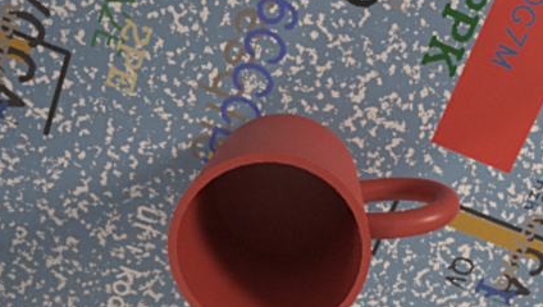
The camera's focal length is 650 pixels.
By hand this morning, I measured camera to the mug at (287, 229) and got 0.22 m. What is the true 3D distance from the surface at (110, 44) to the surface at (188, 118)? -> 0.032 m
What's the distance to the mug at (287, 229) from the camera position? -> 0.22 m
